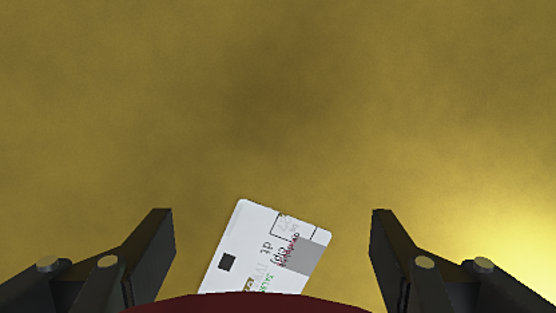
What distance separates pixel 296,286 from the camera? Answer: 207 millimetres.
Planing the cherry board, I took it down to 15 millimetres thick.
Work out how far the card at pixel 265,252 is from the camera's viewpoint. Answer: 199 millimetres.
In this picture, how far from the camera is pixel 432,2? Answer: 147 millimetres.
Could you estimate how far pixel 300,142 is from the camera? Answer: 174 millimetres.
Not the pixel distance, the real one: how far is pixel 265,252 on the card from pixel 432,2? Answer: 150 millimetres.
